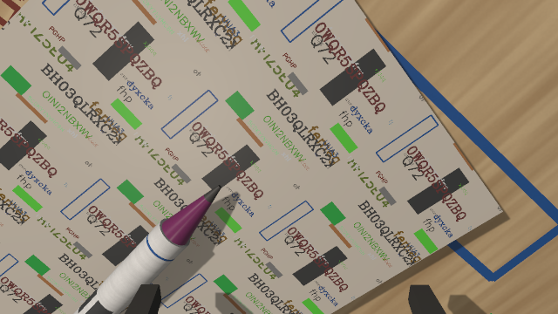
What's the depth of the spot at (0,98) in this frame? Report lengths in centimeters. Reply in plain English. Roughly 15.3 cm.
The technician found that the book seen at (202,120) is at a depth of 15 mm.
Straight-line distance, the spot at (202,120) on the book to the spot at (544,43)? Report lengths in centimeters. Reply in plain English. My estimate is 11.4 cm.
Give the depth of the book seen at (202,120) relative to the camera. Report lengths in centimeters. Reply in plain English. Roughly 15.4 cm. The 15 mm figure must have the wrong number or unit.
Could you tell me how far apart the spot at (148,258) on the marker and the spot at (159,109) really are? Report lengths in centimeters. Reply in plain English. About 5.2 cm.
